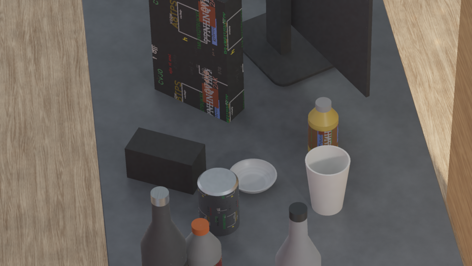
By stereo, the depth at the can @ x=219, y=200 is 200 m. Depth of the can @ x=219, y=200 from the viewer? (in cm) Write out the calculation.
200 m can't be right, so I'll go by the picture.
Real size ≈ 12.6 cm
Endpoints: (217, 167), (220, 236)
Size in pixels = √((220 − 217)² + (236 − 167)²) = 69 px
Focal length ≈ 1820 px
Distance = focal length × real size / size in pixels = 1820 × 12.6 / 69 = 332.3 cm
